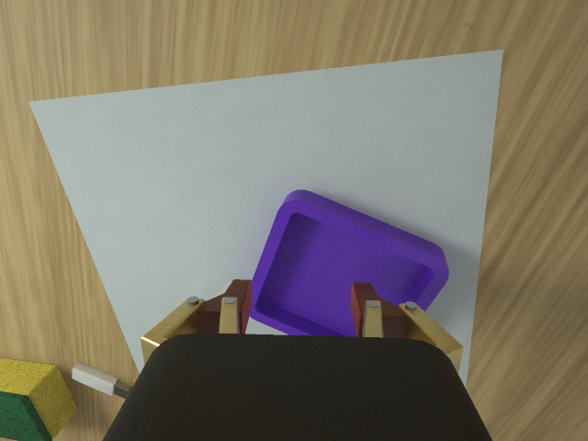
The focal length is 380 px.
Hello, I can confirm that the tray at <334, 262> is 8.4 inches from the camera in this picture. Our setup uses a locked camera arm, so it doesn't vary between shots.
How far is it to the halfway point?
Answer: 4.2 inches
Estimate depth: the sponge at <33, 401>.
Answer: Around 11.8 inches
